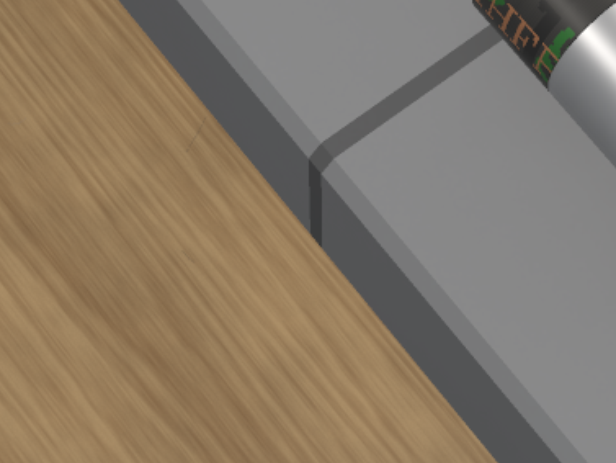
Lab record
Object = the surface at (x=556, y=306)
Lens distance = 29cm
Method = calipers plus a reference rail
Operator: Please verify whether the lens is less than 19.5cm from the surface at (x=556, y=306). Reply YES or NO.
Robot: NO
